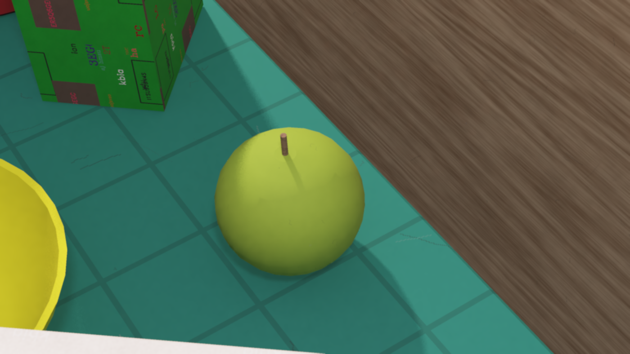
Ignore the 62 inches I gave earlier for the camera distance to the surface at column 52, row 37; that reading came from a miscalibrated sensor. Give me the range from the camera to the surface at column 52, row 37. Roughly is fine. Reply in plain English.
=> The scene depth at the surface at column 52, row 37 is 21 inches.
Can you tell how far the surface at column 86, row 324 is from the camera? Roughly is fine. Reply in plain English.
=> The z-distance from the camera to the surface at column 86, row 324 is 18 inches.
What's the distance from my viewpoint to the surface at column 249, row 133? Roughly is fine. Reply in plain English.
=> The camera is separated from the surface at column 249, row 133 by 21 inches.
